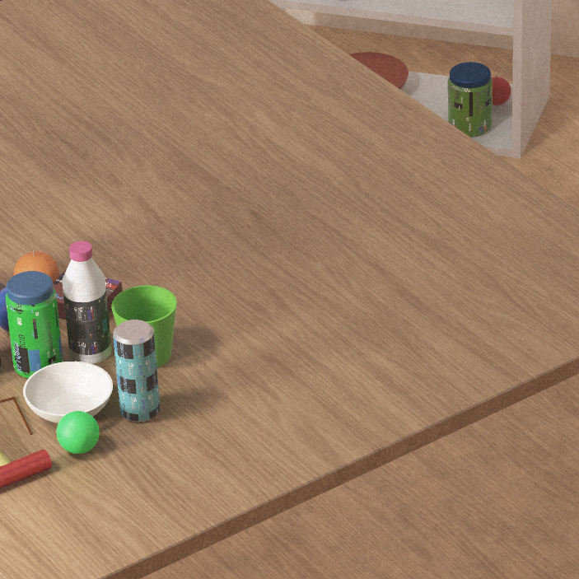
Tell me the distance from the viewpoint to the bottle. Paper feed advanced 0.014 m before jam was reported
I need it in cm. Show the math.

Actual size: about 5.7 cm
Endpoints: (64, 304), (106, 300)
Apparent size = sqrt((106 - 64)^2 + (304 - 300)^2) = 42 px
Focal length: about 2810 px
Distance from the camera = focal length * actual size / apparent size = 2810 * 5.7 / 42 = 381.4 cm
